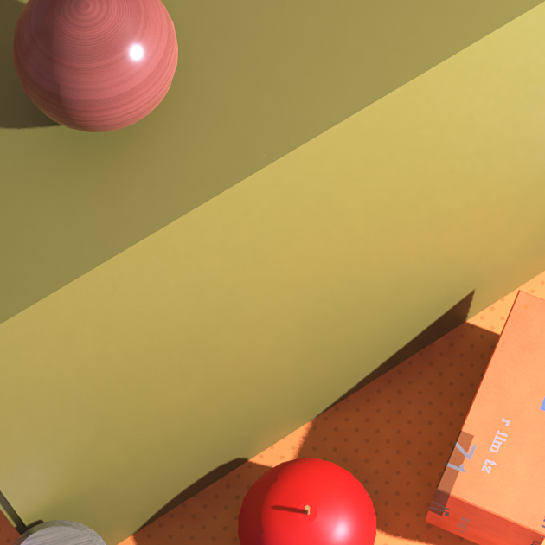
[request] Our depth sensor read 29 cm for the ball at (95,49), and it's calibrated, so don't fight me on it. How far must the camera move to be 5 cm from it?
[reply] 24 cm.
